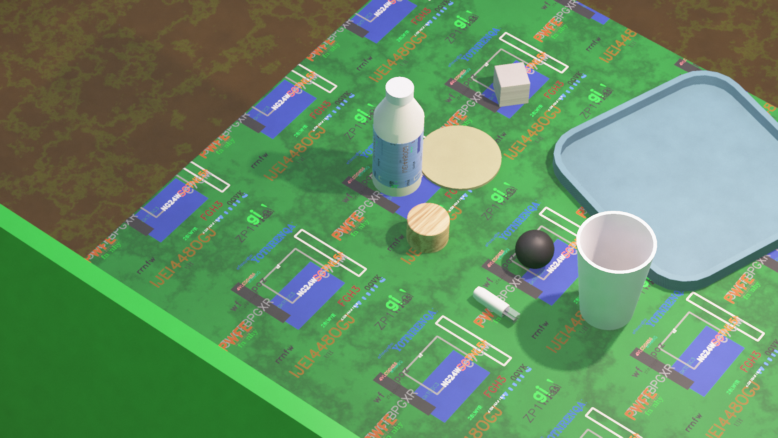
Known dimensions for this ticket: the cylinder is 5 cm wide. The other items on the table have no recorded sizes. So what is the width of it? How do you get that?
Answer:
True size = 5.0 cm, as given
There's nothing to calculate: the width is 5.0 cm.
